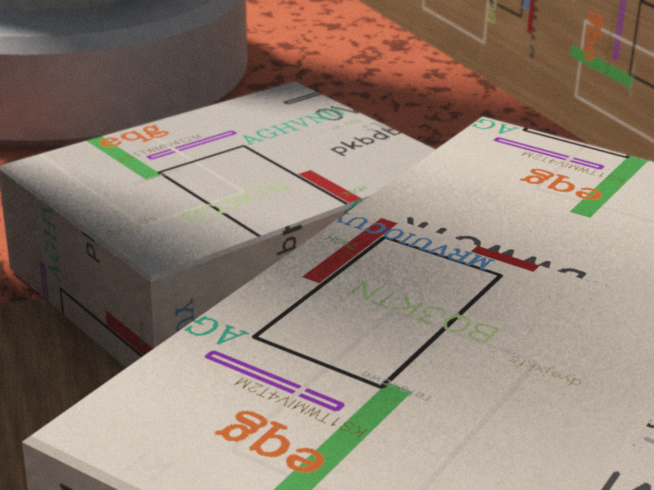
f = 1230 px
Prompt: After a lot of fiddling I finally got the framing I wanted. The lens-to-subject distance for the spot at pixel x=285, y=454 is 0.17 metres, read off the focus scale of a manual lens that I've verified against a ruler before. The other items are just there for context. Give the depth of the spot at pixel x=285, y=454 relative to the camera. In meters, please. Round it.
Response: 0.17 metres

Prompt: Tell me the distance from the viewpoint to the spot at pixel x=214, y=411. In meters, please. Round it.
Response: 0.18 metres

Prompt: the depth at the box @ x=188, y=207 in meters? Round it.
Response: 0.32 metres

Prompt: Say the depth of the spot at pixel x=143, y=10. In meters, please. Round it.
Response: 0.44 metres

